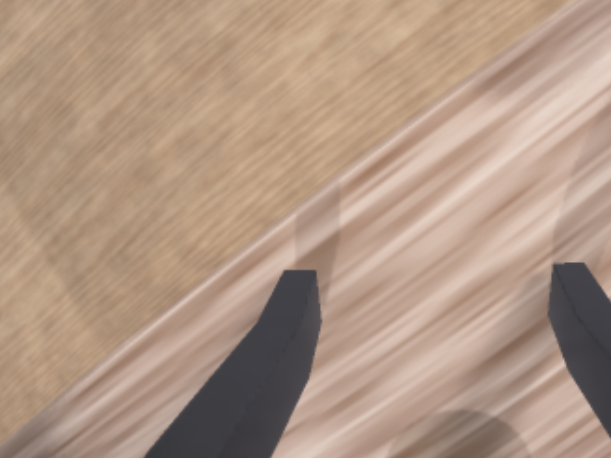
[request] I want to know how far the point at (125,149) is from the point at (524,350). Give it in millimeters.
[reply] 880 millimetres
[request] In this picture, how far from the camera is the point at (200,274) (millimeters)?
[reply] 942 millimetres
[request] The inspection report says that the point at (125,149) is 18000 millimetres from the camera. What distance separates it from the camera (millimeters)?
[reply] 18000 millimetres can't be right. It looks like about 954 millimetres.
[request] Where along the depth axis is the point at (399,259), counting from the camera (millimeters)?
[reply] 178 millimetres
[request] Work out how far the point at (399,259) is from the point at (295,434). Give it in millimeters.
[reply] 69 millimetres
